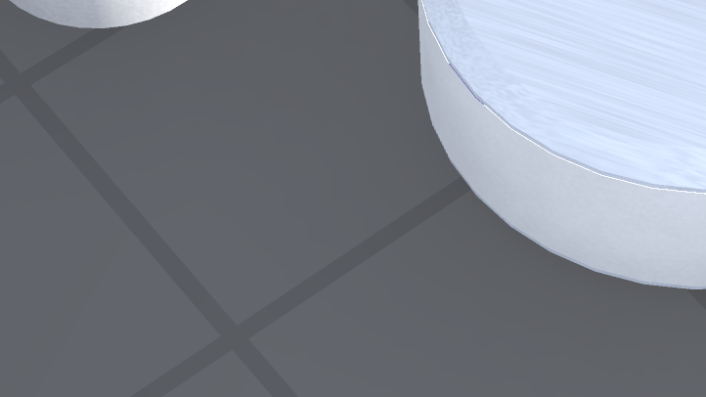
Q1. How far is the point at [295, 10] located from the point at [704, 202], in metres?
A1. 0.087

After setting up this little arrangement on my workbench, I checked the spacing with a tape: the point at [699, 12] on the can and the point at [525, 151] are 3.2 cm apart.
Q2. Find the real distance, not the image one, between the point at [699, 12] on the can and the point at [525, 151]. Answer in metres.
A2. 0.032

